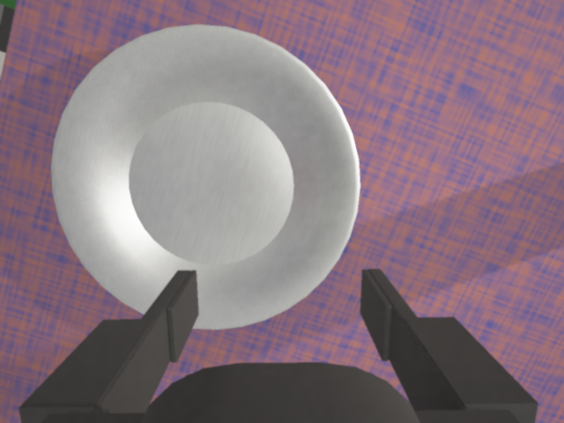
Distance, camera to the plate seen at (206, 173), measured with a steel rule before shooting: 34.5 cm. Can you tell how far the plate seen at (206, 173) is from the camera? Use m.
0.345m
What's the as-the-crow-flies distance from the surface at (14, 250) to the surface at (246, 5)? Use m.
around 0.333m
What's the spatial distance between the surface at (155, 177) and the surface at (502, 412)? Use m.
around 0.319m
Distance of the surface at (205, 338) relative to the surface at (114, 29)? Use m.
around 0.32m
